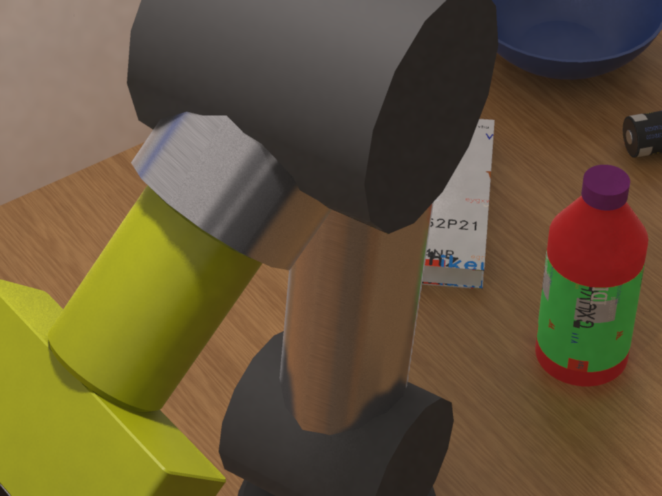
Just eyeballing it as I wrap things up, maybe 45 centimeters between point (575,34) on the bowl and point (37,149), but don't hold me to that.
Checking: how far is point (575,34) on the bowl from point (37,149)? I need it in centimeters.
49.5 centimeters
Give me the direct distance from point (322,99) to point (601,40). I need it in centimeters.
92.2 centimeters
